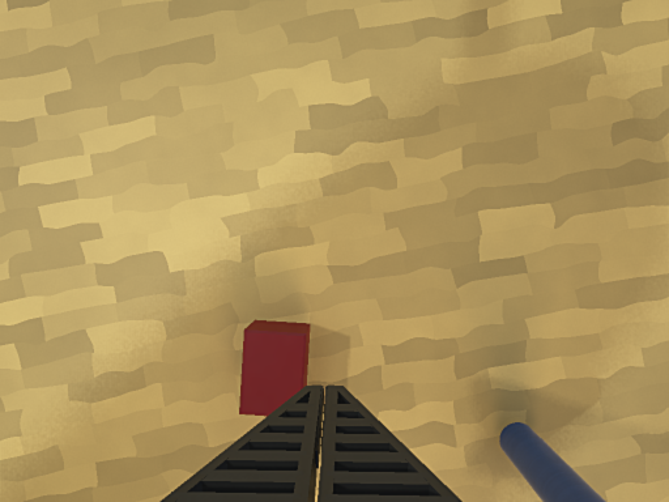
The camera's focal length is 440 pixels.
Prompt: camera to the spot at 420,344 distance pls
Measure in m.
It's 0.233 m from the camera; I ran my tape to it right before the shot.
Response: 0.233 m, as you mentioned.

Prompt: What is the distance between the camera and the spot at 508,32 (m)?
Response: It's 0.229 m away.

